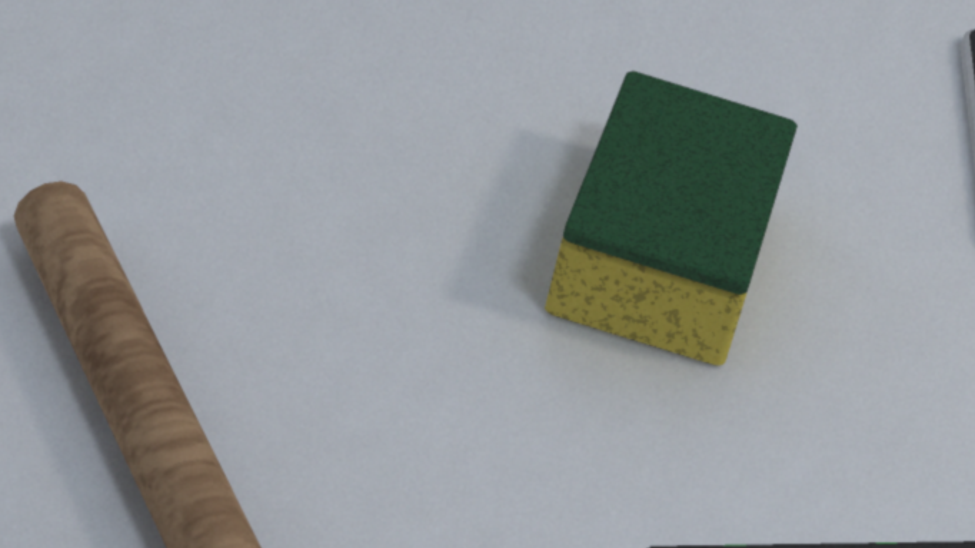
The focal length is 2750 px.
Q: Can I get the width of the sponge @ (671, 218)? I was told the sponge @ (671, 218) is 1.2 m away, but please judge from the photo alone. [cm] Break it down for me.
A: Depth ≈ 94.5 cm
Opposite edges: (580, 189), (761, 244)
Span in the image = √((761 − 580)² + (244 − 189)²) = 189 px
True span = depth × span in the image / focal length = 94.5 × 189 / 2750 = 6.5 cm
